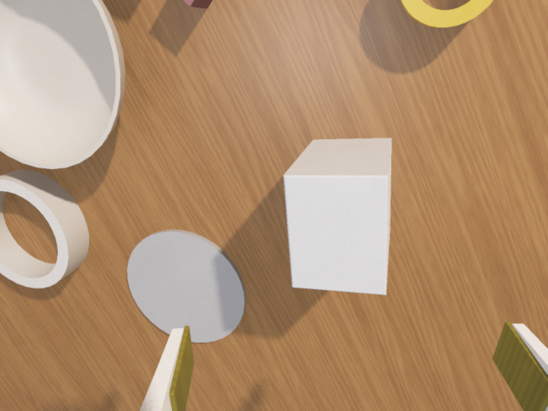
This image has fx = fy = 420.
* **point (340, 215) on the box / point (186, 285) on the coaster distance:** 18 cm
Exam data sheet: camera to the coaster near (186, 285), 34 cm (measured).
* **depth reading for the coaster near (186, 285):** 34 cm
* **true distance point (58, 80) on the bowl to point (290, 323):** 25 cm
